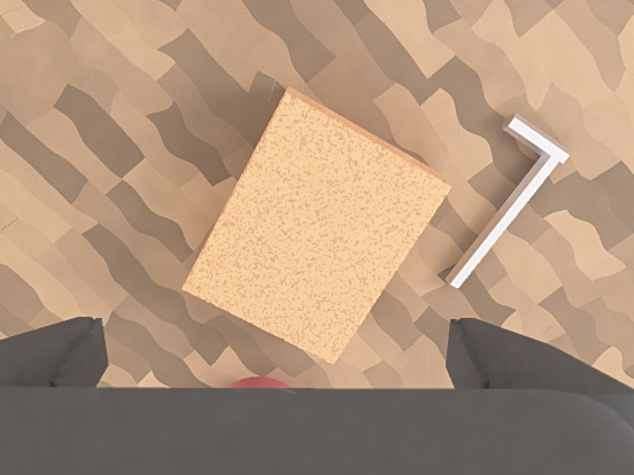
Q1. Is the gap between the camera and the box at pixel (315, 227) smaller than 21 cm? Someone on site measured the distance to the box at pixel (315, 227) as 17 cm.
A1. yes

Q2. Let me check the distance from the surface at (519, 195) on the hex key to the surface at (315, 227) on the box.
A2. approx. 7 cm

